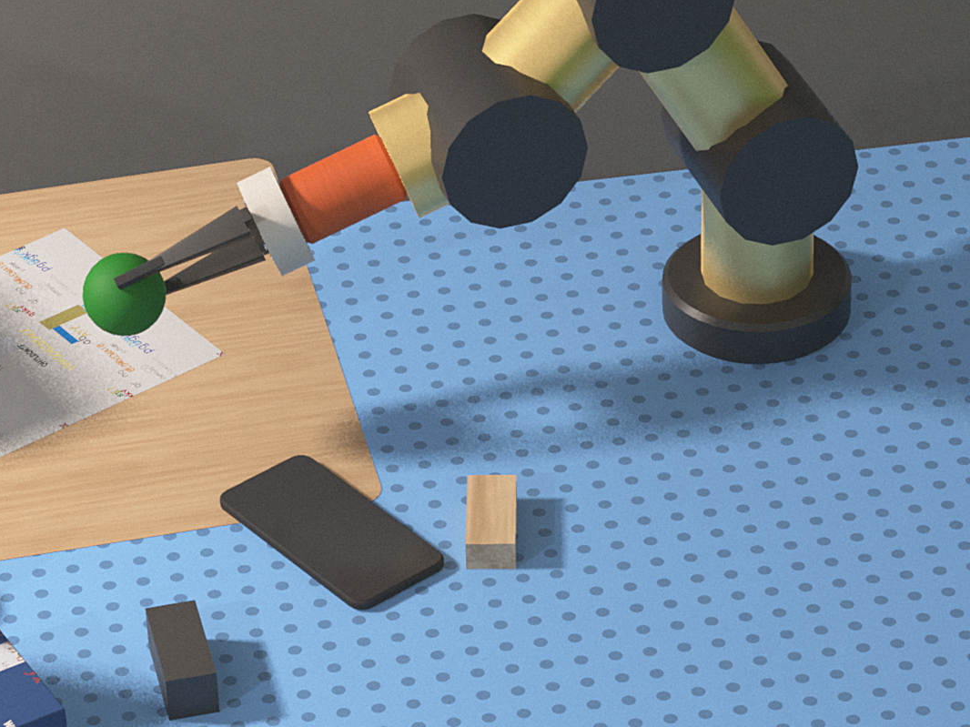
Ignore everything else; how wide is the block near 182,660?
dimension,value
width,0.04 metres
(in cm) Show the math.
True size ~ 4.0 cm (from the question)
So the width is 4.0 cm.
